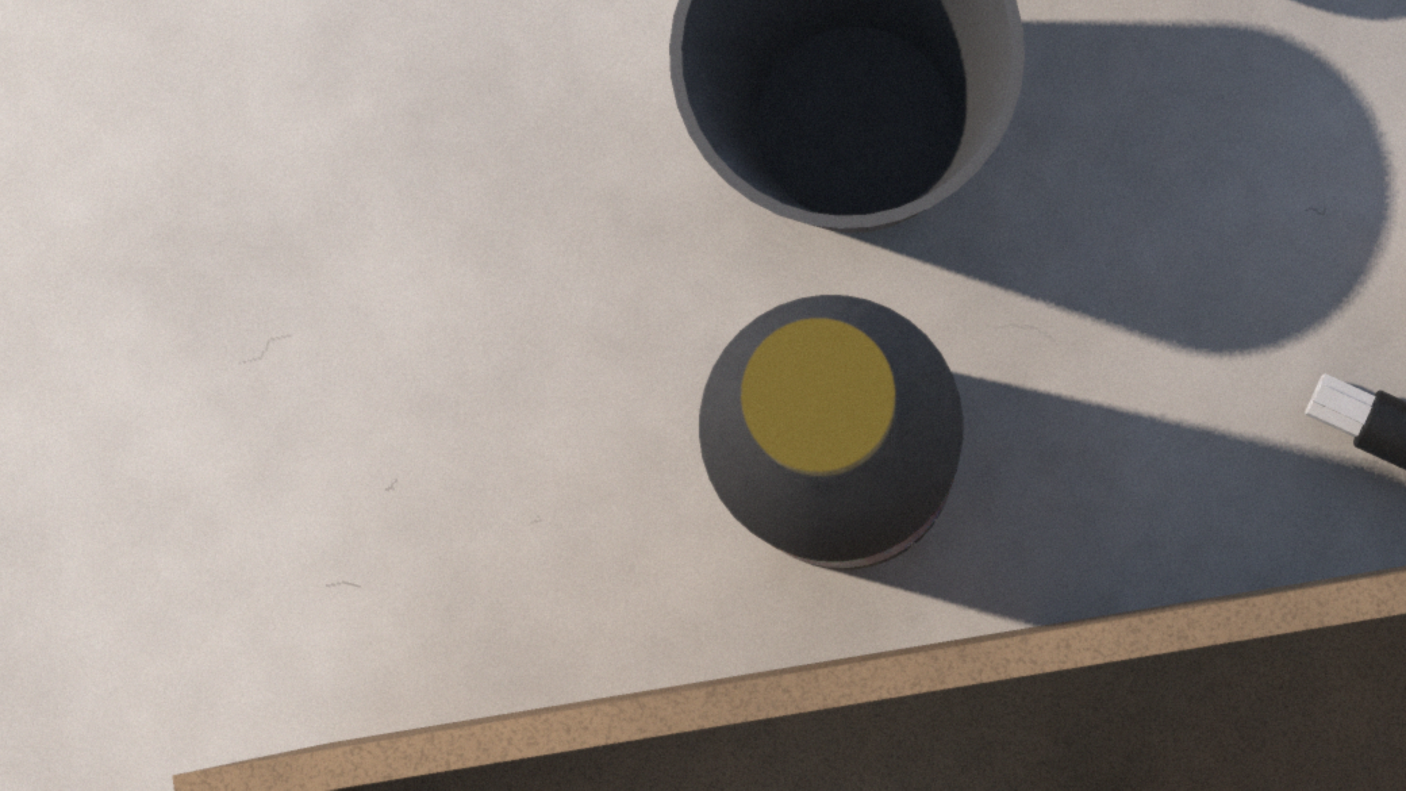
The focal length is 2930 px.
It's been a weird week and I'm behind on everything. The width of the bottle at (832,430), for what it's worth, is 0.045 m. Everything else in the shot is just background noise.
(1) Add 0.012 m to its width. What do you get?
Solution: 0.057 m
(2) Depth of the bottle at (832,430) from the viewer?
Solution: Around 0.435 m
